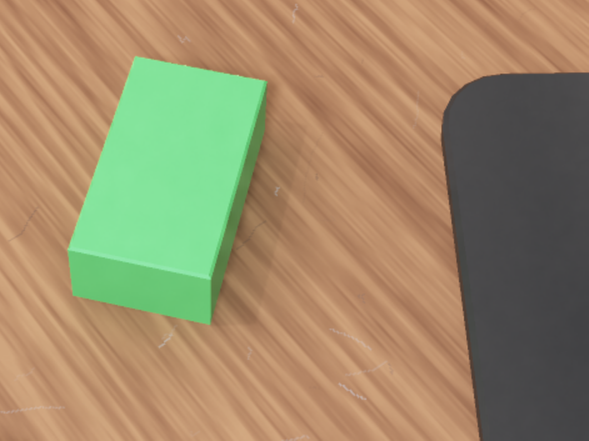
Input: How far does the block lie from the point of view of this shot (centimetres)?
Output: That's 57.1 centimeters.
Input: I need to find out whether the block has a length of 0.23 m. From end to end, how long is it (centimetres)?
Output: Around 9 centimeters long.
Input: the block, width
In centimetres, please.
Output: My estimate is 5.2 centimeters.
